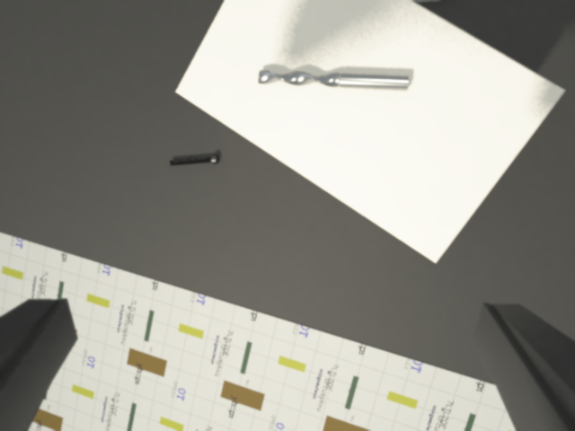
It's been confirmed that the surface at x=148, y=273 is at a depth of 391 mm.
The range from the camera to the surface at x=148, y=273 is 391 mm.
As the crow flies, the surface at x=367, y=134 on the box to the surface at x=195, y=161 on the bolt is 172 mm.
